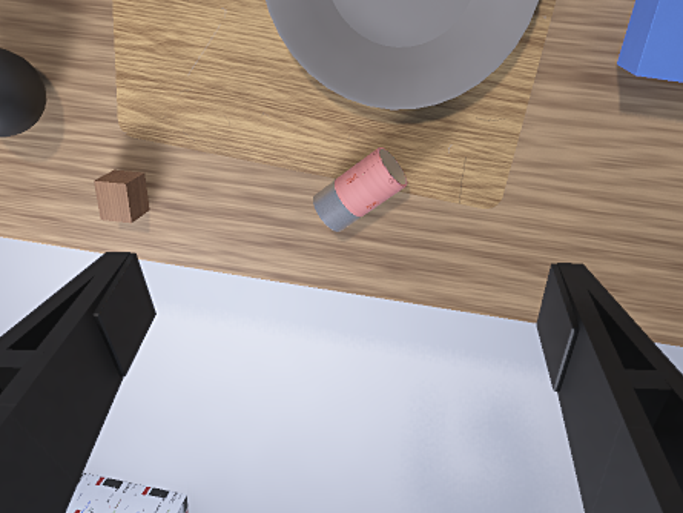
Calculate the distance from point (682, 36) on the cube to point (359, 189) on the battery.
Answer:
~20.8 centimeters.
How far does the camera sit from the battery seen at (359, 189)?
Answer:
~37.3 centimeters.
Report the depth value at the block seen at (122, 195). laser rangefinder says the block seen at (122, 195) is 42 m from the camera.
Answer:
It looks closer to 42.5 centimeters, so I'd double-check that 42 m.
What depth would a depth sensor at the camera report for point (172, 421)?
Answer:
~166.7 centimeters.
